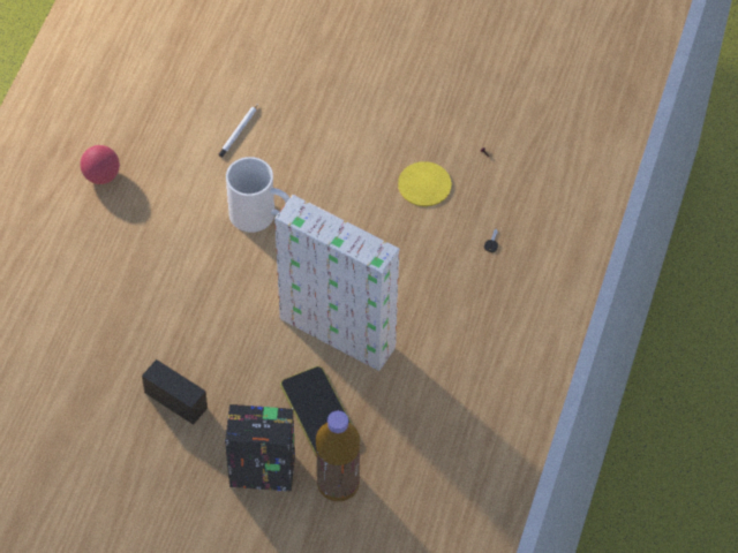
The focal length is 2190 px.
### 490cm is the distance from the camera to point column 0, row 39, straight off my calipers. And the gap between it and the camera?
490cm

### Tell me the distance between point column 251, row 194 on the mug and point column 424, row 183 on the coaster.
32cm

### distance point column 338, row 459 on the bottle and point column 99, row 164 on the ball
72cm

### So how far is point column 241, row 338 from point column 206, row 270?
14cm

